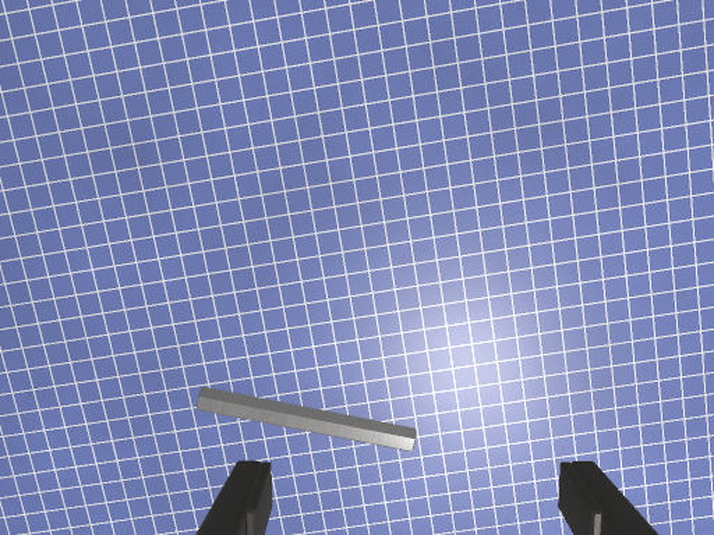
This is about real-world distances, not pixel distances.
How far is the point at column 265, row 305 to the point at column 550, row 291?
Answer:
10.7 cm
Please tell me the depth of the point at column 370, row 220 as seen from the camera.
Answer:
22.4 cm
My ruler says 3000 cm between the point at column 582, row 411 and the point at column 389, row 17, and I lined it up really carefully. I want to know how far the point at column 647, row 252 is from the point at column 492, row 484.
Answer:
10.7 cm
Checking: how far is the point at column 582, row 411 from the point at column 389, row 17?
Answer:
About 16.4 cm, going by the photo. Is 3000 cm a typo?
